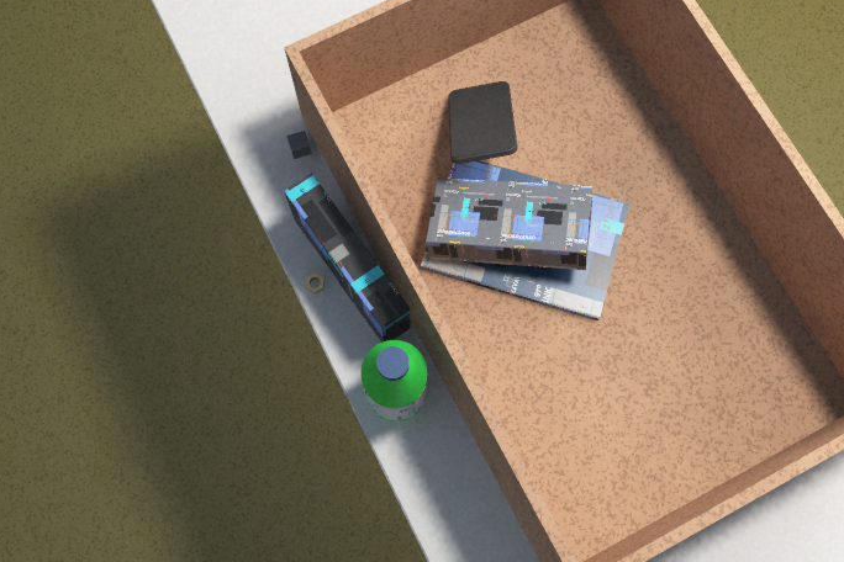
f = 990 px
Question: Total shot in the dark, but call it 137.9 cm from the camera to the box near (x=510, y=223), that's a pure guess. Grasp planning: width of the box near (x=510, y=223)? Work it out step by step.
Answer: Depth ≈ 107.7 cm
Edges: (506, 264), (512, 182)
Size in the image = √((512 − 506)² + (264 − 182)²) = 82 px
Actual size = depth × size in the image / focal length = 107.7 × 82 / 990 = 8.9 cm
